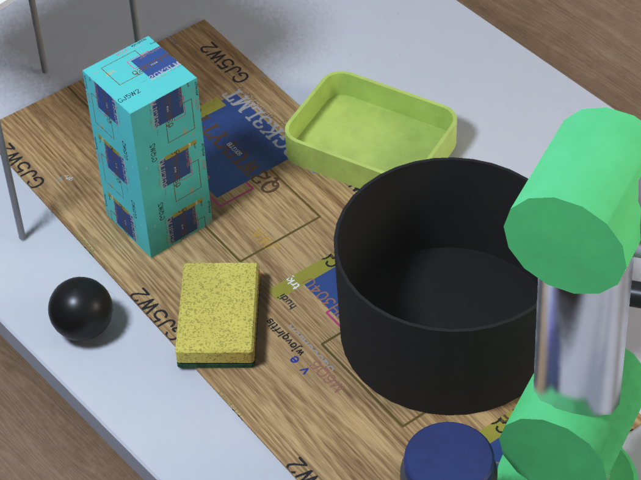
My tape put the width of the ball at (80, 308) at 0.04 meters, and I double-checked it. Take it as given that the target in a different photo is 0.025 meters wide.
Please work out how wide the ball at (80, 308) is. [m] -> Using the given value, 0.04 meters.
